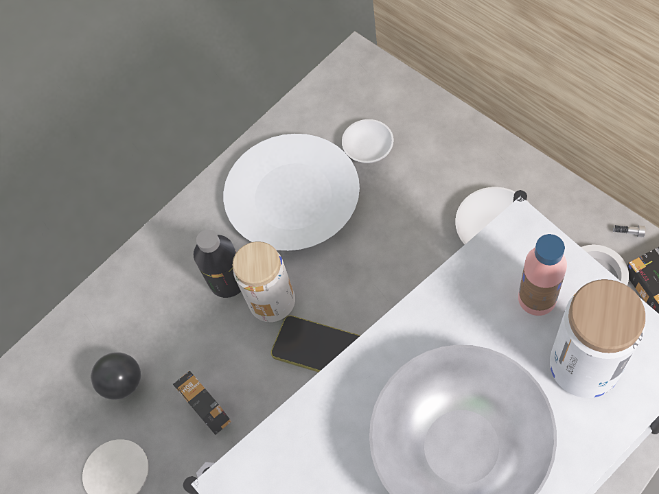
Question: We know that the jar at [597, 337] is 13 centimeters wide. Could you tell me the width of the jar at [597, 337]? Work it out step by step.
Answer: Physical size: about 13.0 cm (your figure)
Answer: 13.0 cm
